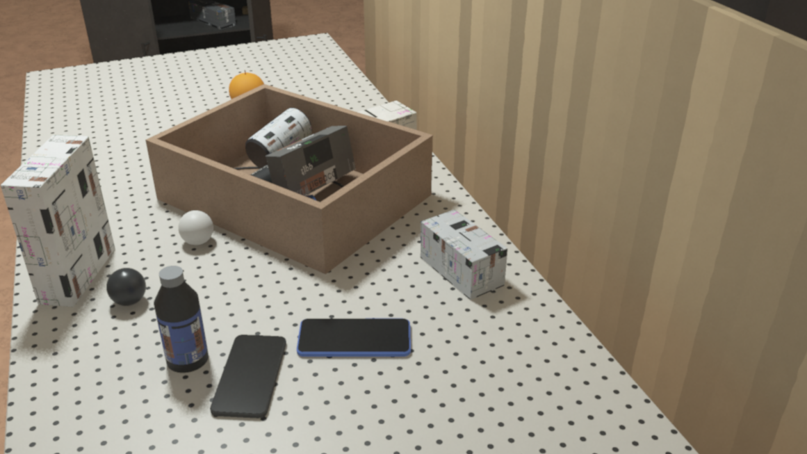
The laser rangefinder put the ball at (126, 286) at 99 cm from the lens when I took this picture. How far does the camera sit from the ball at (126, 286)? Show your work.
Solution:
Distance from the camera = 99.0 cm (given)
There's nothing to calculate: the depth is 99.0 cm.
